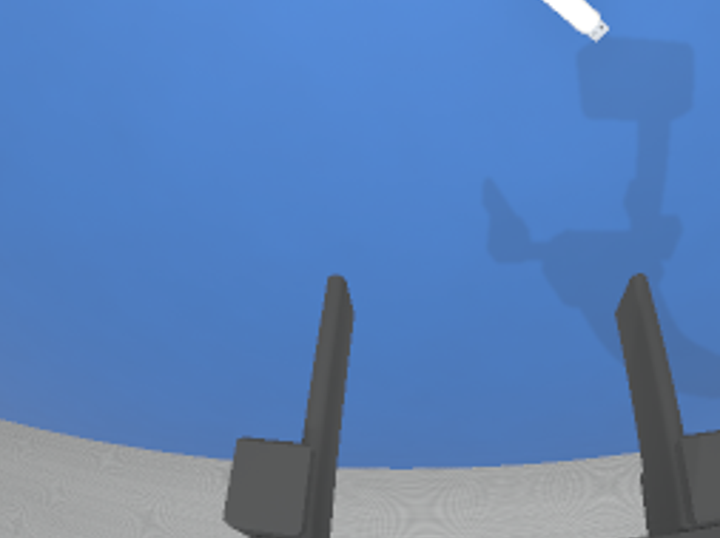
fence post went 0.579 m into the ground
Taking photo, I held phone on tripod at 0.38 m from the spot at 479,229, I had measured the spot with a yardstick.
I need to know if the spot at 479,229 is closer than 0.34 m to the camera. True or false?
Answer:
false
